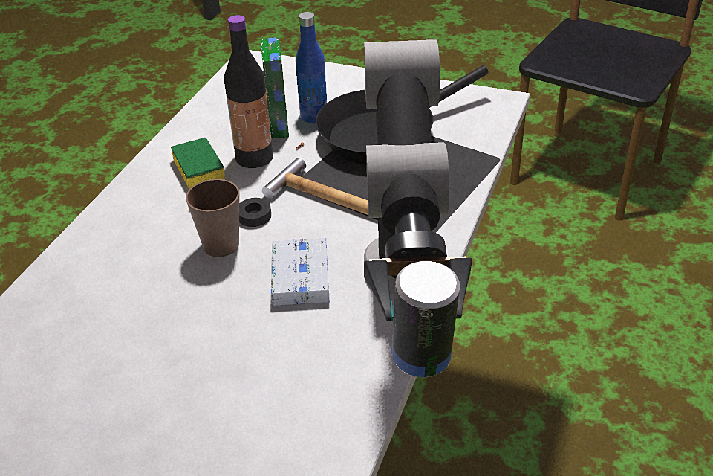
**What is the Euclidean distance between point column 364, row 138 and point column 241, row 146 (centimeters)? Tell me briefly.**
About 25.9 cm, straight-line.

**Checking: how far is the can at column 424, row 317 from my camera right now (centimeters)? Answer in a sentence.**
I'd say 87.8 cm.

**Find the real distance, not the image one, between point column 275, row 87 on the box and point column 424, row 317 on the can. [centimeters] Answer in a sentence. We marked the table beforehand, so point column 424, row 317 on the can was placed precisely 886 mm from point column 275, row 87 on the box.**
I get 88.6 cm.

